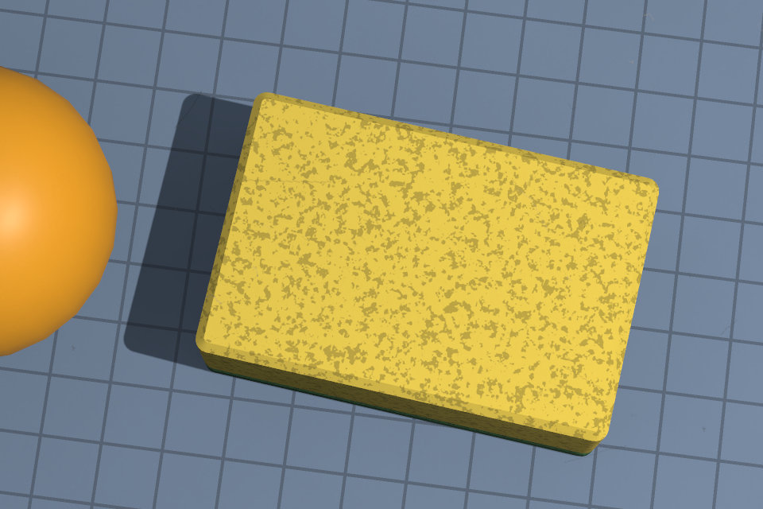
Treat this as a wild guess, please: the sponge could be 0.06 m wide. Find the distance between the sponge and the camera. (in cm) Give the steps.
Real span ≈ 6.8 cm
Opposite edges: (395, 413), (458, 135)
Span in pixels = √((458 − 395)² + (413 − 135)²) = 285 px
Focal length ≈ 2380 px
Distance from the camera = focal length × real span / span in pixels = 2380 × 6.8 / 285 = 56.8 cm
